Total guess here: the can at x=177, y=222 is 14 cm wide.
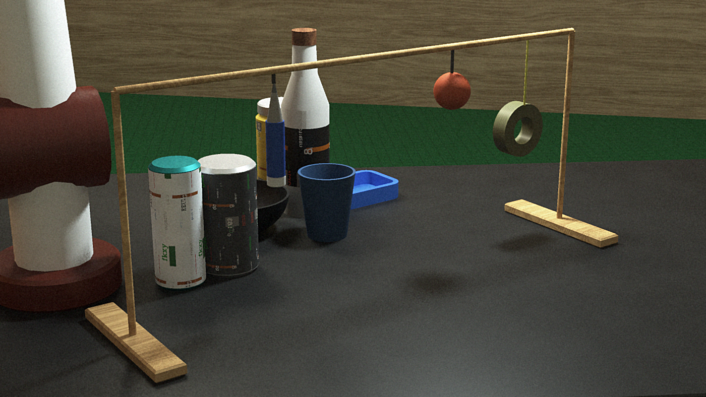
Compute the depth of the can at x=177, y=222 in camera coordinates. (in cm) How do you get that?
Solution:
Real size ≈ 5.2 cm
Edge pixels: (151, 224), (203, 222)
Size in the image = √((203 - 151)² + (224 - 222)²) = 52 px
Focal length ≈ 1020 px
Depth = focal length × real size / size in the image = 1020 × 5.2 / 52 = 102.0 cm
